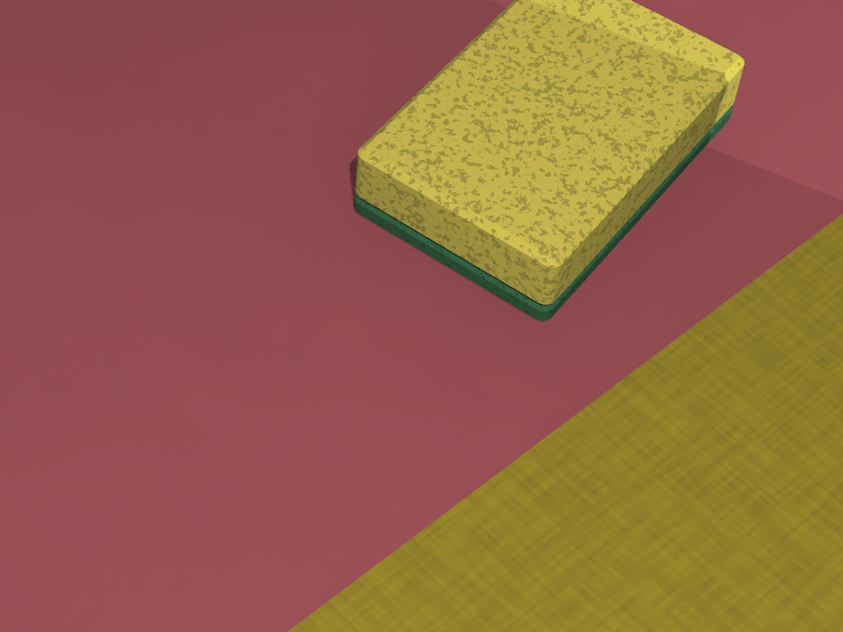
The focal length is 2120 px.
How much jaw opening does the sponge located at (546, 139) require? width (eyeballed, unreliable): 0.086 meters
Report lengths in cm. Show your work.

Depth ≈ 59.5 cm
Edges: (459, 53), (641, 217)
Size in pixels = sqrt((641 - 459)^2 + (217 - 53)^2) = 245 px
Physical size = depth * size in pixels / focal length = 59.5 * 245 / 2120 = 6.9 cm
